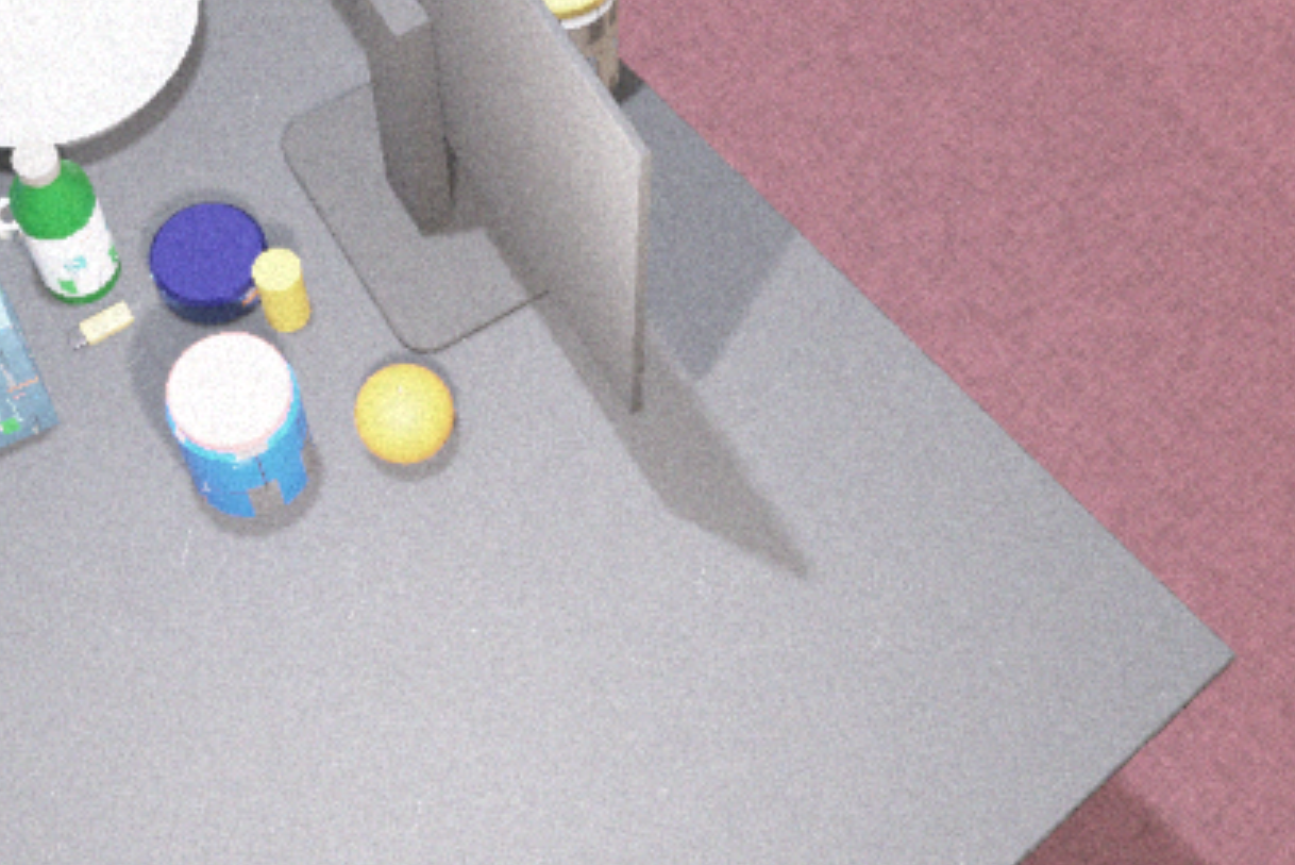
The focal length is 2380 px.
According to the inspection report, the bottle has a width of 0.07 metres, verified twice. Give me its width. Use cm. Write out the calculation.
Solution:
Physical span = 7.0 cm (from the question)
Answer: 7.0 cm
